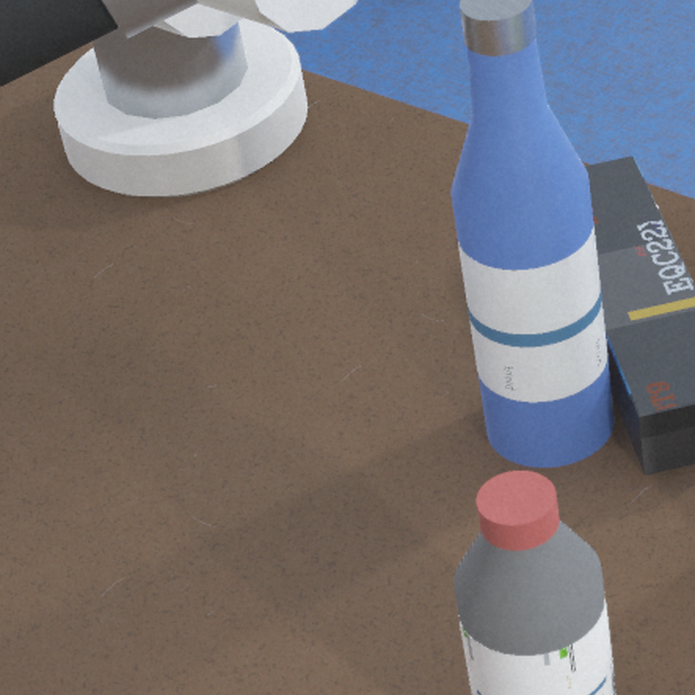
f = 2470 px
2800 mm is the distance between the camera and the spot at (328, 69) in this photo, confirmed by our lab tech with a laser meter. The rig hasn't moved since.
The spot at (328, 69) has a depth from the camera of 2800 mm.
